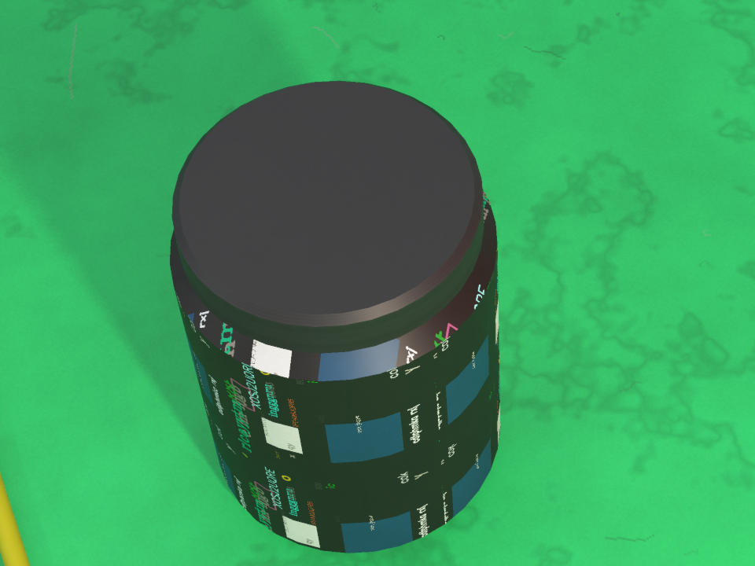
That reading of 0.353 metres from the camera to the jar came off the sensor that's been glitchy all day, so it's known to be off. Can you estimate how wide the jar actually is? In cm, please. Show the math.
Depth ≈ 46.5 cm
Edge pixels: (183, 320), (498, 314)
Span in pixels = √((498 − 183)² + (320 − 314)²) = 315 px
Focal length ≈ 1900 px
Physical span = depth × span in pixels ÷ focal length = 46.5 × 315 ÷ 1900 = 7.7 cm
